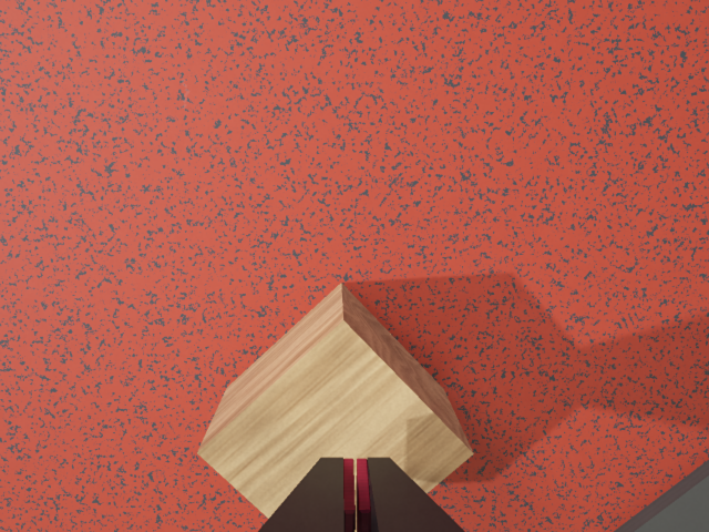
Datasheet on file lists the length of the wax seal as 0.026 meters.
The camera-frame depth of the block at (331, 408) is 0.146 meters.
